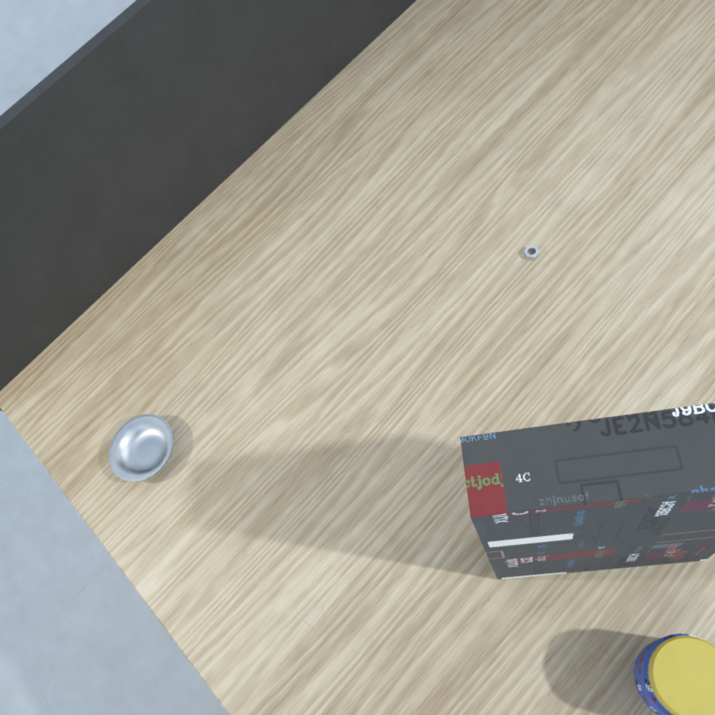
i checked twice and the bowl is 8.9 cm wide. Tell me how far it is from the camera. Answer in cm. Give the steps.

True size = 8.9 cm (your figure)
Endpoints: (115, 473), (166, 422)
Size in pixels = √((166 − 115)² + (473 − 422)²) = 72 px
Focal length ≈ 660 px
Depth = focal length × true size ÷ size in pixels = 660 × 8.9 ÷ 72 = 81.6 cm
